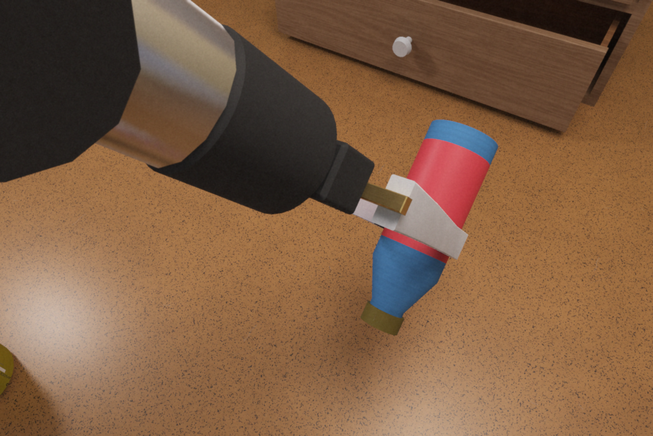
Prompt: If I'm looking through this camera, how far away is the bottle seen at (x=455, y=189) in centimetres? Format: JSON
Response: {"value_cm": 31.4}

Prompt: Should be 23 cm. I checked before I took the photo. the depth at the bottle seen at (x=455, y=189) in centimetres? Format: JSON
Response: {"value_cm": 23}

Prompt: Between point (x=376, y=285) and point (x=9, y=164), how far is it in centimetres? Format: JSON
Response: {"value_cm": 18.6}

